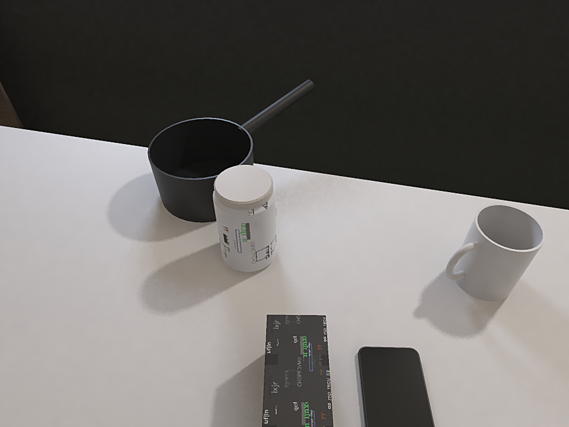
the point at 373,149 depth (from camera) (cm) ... 108.3
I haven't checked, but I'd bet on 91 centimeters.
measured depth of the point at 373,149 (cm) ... 108.3
